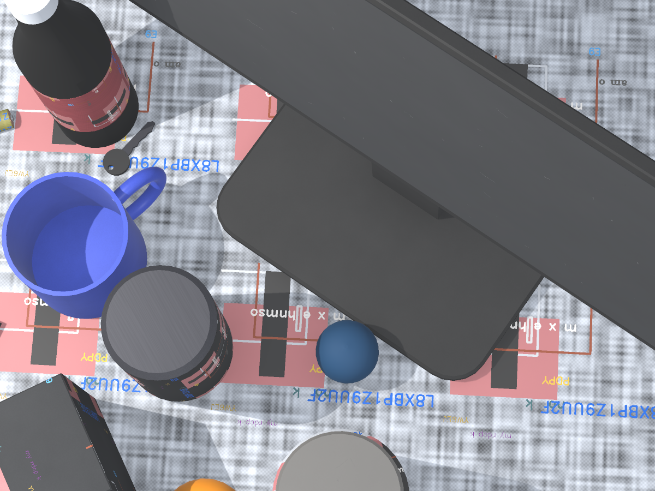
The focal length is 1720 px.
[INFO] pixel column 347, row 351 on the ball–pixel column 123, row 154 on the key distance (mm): 222
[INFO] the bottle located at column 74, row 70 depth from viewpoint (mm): 1081
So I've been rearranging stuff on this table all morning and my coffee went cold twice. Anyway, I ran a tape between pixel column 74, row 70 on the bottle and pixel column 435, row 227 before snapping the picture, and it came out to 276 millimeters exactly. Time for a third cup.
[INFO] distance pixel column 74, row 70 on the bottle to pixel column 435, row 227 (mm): 276
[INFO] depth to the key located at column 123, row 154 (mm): 1219
